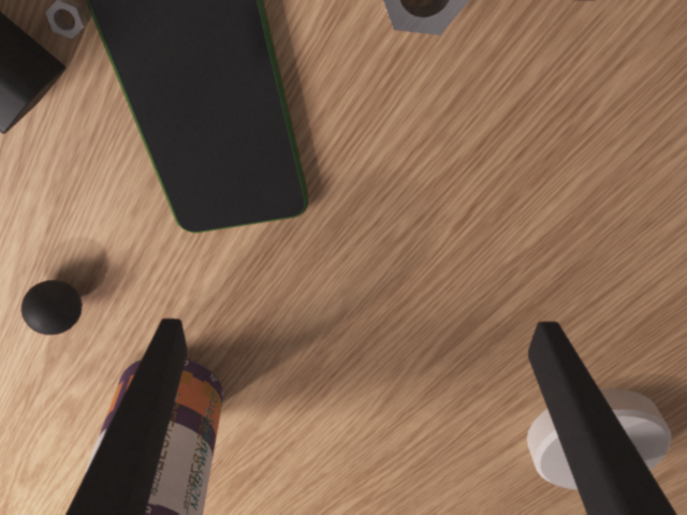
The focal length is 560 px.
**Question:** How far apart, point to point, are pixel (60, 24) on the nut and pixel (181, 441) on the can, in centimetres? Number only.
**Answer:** 21

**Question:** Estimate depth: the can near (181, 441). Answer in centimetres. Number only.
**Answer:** 30

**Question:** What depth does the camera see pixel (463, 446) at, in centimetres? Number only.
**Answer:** 41.1

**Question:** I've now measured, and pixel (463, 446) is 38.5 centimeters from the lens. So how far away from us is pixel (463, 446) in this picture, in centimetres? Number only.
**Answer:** 38.5

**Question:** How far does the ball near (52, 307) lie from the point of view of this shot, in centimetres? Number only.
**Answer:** 26.9

